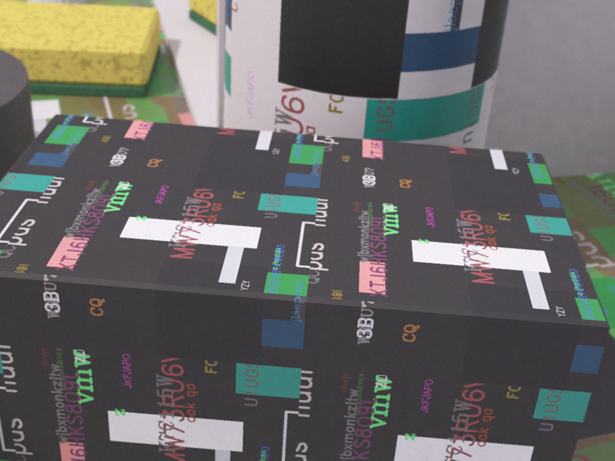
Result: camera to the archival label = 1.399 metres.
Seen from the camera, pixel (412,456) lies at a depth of 0.178 metres.
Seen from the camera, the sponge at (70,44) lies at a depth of 0.425 metres.
